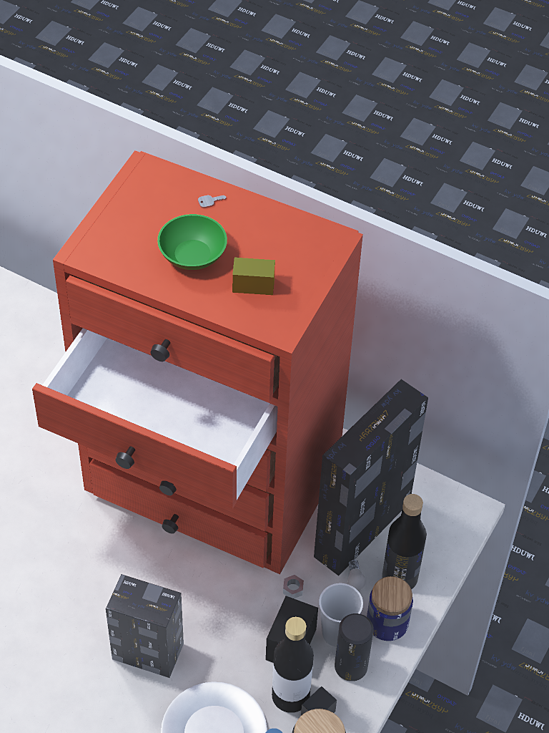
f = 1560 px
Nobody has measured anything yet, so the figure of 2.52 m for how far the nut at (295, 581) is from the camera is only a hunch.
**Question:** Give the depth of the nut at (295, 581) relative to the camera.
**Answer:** Its depth is about 2.56 m.

